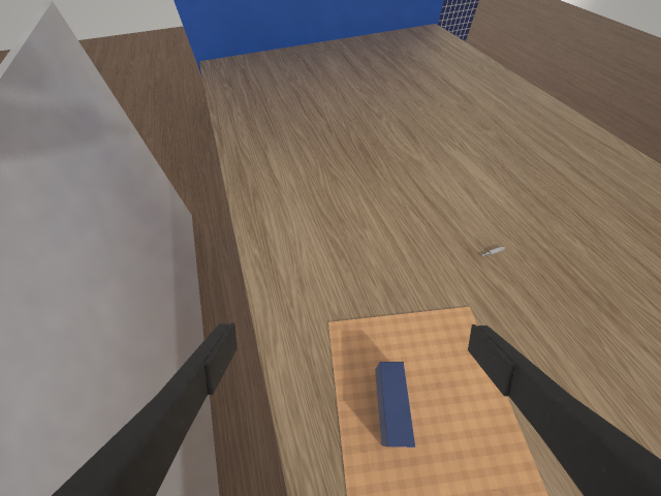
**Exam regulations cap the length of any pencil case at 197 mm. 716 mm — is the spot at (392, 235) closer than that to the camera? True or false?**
true

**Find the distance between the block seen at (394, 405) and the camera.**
349 mm

